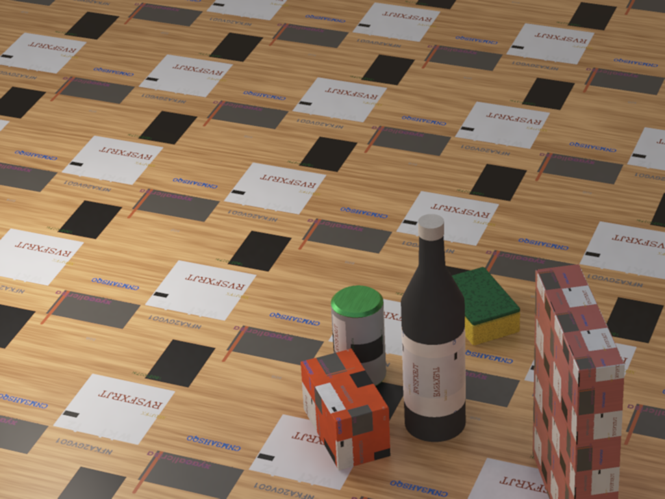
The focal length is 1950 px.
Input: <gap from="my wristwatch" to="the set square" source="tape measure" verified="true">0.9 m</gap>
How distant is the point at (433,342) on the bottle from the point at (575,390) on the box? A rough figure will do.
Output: My estimate is 0.3 m.
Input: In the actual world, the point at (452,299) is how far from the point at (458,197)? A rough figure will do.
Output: Looks like 0.6 m.
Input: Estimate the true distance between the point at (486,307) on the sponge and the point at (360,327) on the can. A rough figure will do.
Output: Estimated: 0.2 m.
